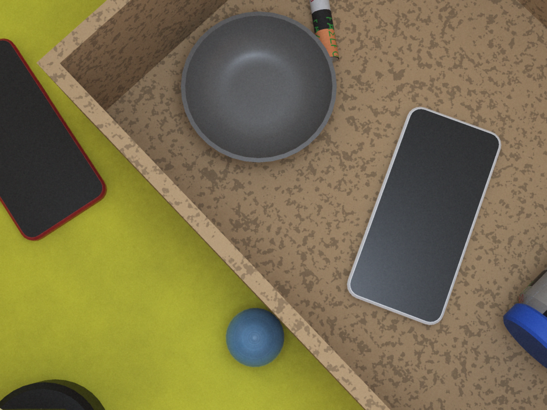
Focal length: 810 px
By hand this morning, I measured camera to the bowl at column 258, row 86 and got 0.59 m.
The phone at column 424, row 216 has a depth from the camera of 0.57 m.
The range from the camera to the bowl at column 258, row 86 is 0.59 m.
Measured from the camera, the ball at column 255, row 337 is 0.53 m away.
